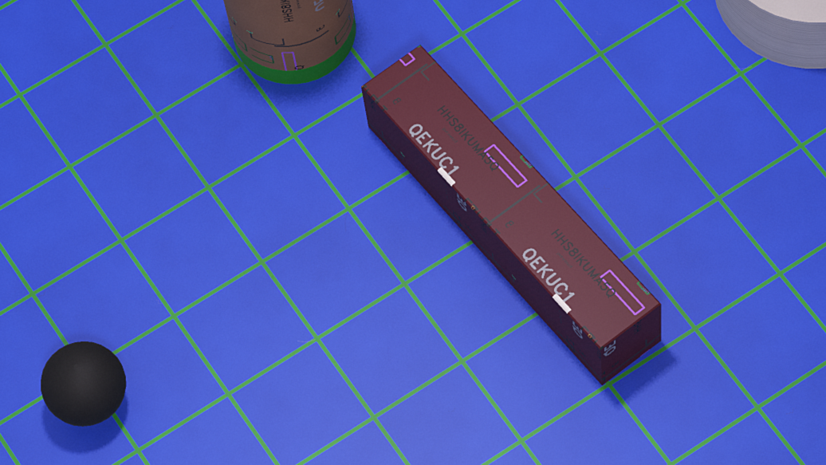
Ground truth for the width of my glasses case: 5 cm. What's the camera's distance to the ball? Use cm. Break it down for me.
Physical size ~ 4.2 cm
Edges: (41, 384), (125, 384)
Apparent size = 125 - 41 = 84 px
Focal length ~ 3010 px
Distance = focal length * physical size / apparent size = 3010 * 4.2 / 84 = 150.5 cm
